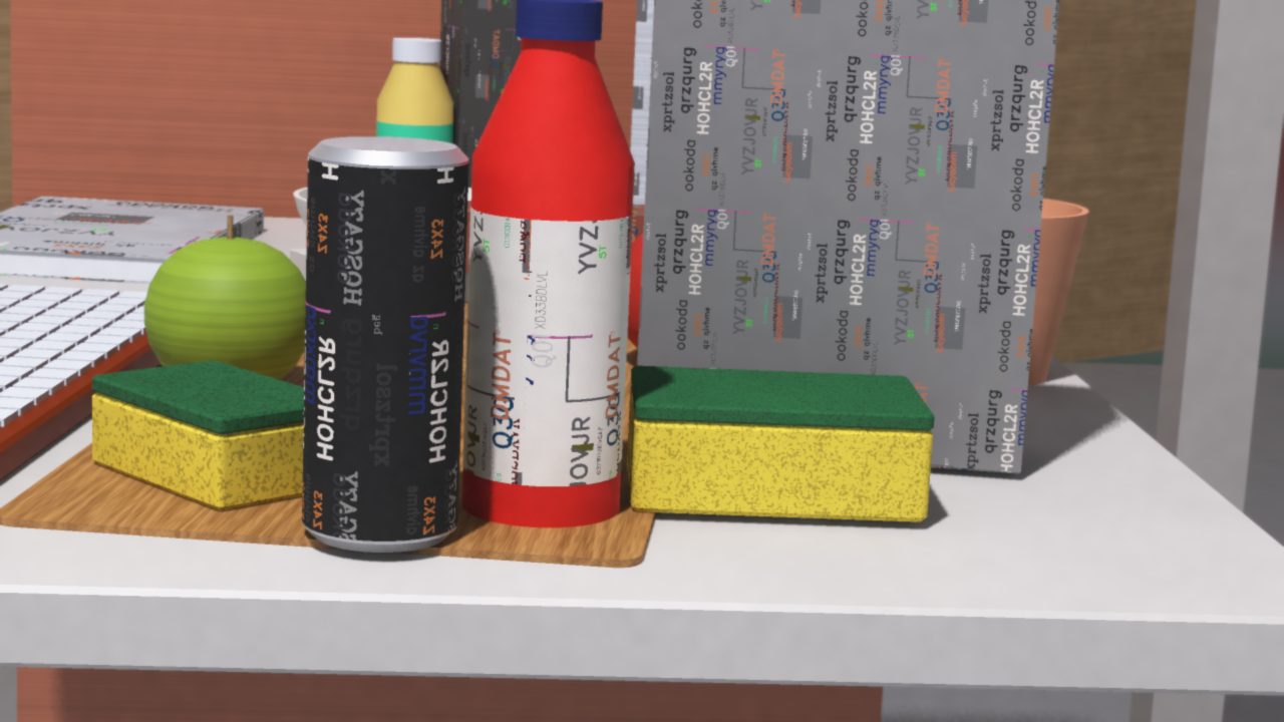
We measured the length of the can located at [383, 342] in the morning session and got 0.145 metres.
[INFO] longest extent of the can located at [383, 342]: 0.145 metres
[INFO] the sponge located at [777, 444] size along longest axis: 0.116 metres
